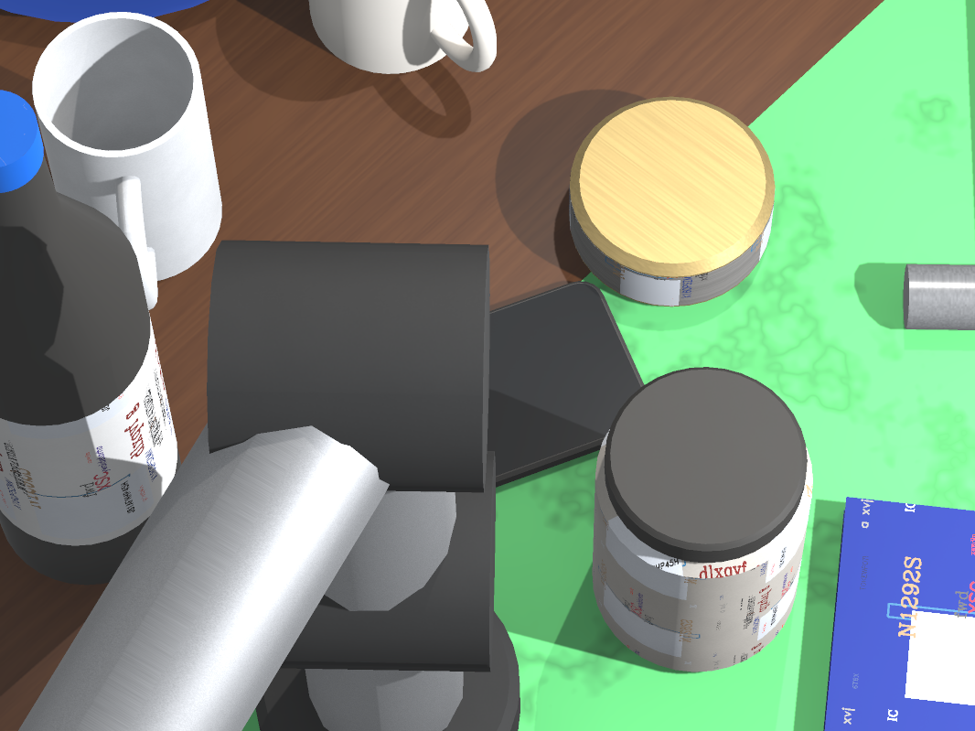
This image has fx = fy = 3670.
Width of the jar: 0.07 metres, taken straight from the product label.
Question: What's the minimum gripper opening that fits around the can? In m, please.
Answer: Approximately 0.07 metres.

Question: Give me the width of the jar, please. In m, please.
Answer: 0.07 metres.

